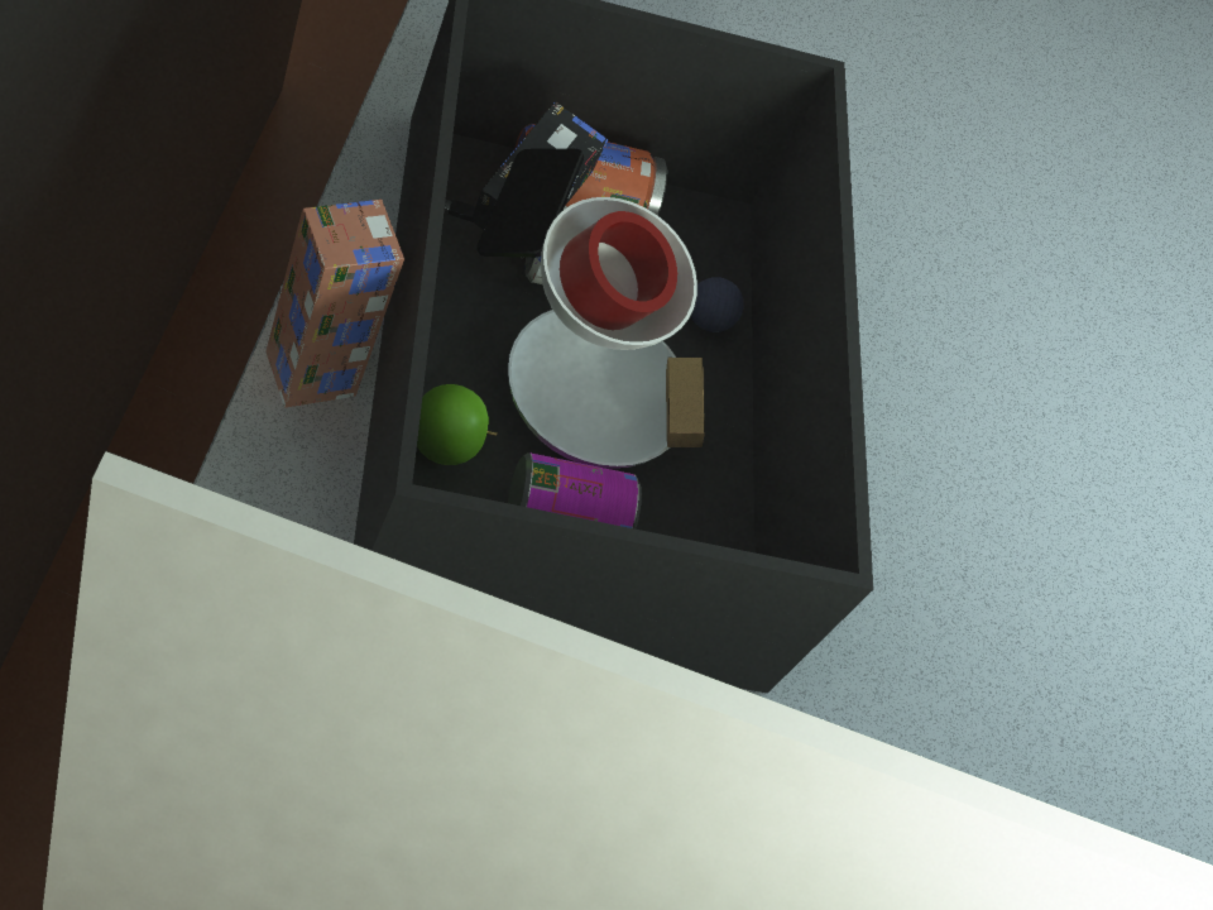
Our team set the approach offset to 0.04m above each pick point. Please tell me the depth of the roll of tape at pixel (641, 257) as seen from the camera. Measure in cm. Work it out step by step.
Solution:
Physical span ~ 10.8 cm
Edge pixels: (571, 302), (666, 239)
Span in pixels = sqrt((666 - 571)**2 + (302 - 239)**2) = 114 px
Focal length ~ 1670 px
Depth = focal length * physical span / span in pixels = 1670 * 10.8 / 114 = 158.2 cm
